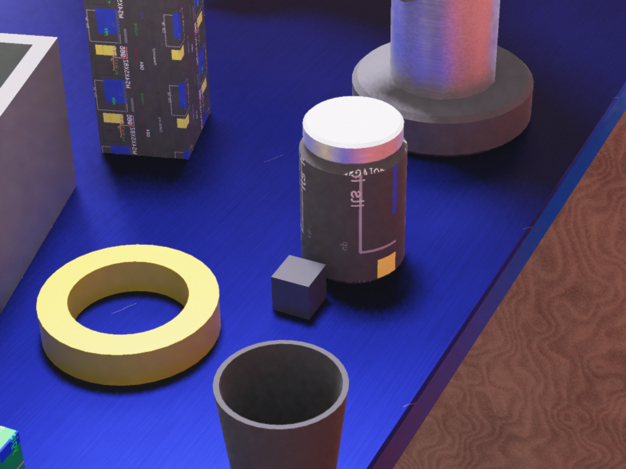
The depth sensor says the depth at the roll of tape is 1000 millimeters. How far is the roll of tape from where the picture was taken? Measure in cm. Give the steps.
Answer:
Distance = 100.0 cm (from the question)
No estimate is needed, so the answer is 100.0 cm.
